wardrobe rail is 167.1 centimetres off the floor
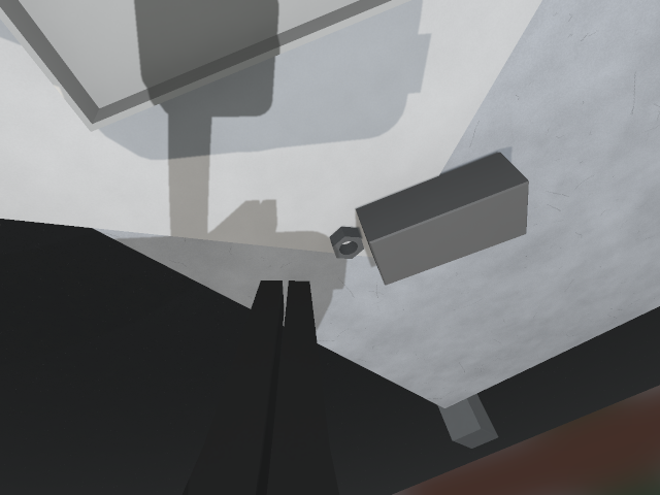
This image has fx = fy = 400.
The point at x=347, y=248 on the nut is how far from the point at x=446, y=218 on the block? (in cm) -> 7 centimeters.
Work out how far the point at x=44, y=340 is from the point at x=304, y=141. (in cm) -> 190.7 centimeters.
